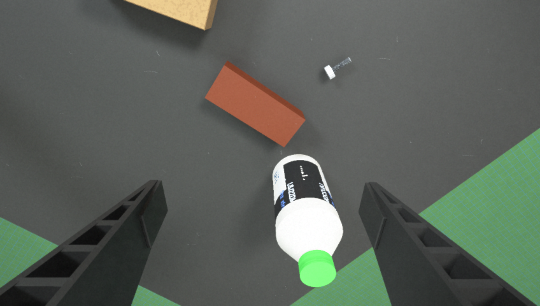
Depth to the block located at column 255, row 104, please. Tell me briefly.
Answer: 29.7 cm from the camera.
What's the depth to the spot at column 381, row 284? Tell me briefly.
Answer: That's 154.5 cm.
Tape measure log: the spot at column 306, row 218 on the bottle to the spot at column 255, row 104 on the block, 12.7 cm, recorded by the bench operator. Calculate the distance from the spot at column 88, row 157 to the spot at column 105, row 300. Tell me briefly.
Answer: It comes to 33.5 cm.
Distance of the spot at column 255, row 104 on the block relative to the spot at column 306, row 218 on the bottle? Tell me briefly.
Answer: I get 12.7 cm.
